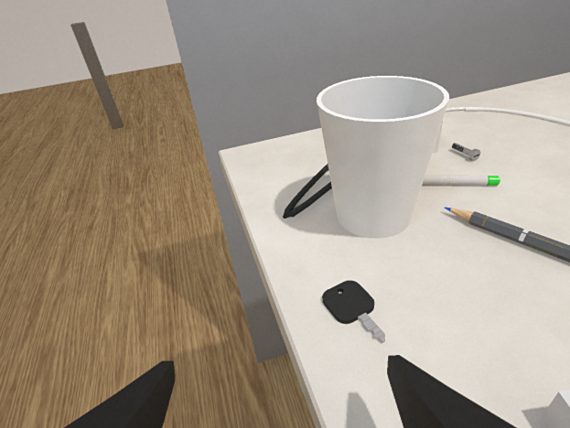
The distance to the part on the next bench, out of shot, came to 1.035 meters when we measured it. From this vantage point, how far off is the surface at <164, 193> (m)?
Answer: 1.958 meters
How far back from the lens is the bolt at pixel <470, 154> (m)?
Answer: 0.348 meters
